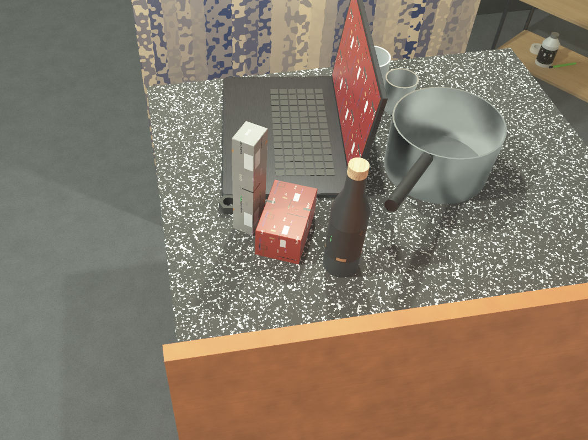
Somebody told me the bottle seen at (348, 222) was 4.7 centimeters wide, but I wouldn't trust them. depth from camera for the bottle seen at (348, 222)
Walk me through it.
Actual size ≈ 5.8 cm
Opposite edges: (330, 213), (367, 221)
Size in pixels = √((367 − 330)² + (221 − 213)²) = 38 px
Focal length ≈ 650 px
Depth = focal length × actual size / size in pixels = 650 × 5.8 / 38 = 99.2 cm
